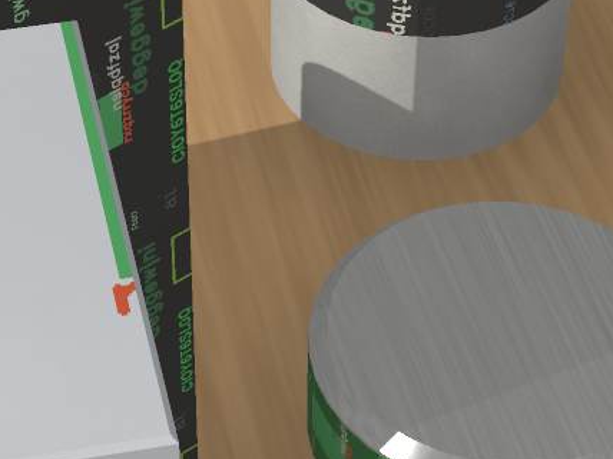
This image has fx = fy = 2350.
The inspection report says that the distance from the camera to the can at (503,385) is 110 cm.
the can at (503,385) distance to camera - 110 cm
